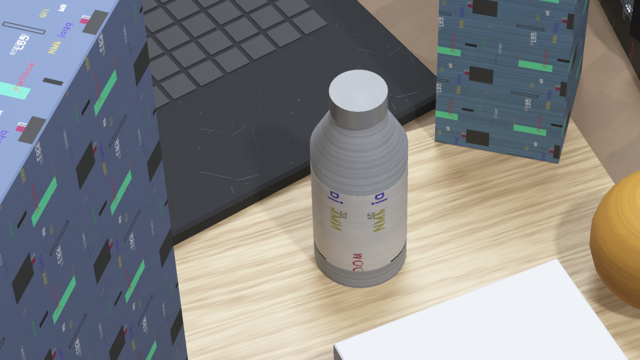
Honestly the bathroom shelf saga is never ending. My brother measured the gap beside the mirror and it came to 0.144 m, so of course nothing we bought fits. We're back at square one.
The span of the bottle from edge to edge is 0.051 m.
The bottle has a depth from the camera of 0.967 m.
